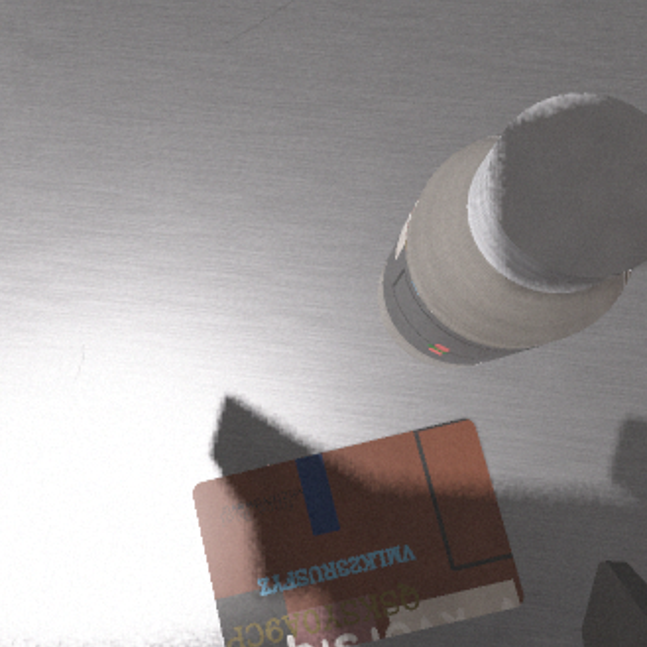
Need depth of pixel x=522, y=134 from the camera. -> 10.5 cm
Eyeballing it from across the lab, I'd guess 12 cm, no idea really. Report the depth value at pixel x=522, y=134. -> 10.5 cm
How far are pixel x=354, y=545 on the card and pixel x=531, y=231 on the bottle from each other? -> 11.8 cm
